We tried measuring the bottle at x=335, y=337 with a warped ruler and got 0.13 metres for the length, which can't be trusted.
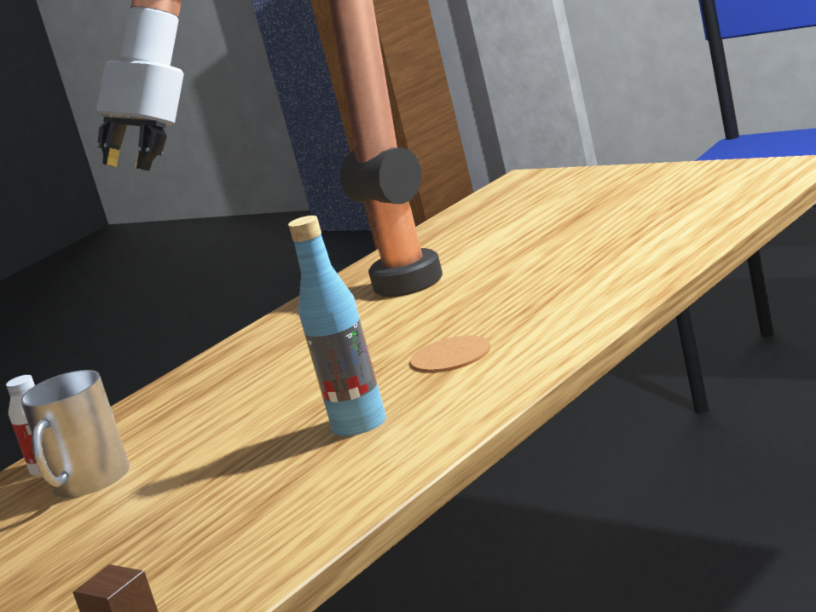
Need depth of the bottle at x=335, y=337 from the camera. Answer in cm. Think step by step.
Real size ≈ 23.7 cm
Opposite edges: (301, 217), (362, 433)
Apparent size = sqrt((362 - 301)^2 + (433 - 217)^2) = 224 px
Focal length ≈ 1380 px
Distance = focal length * real size / apparent size = 1380 * 23.7 / 224 = 146.0 cm
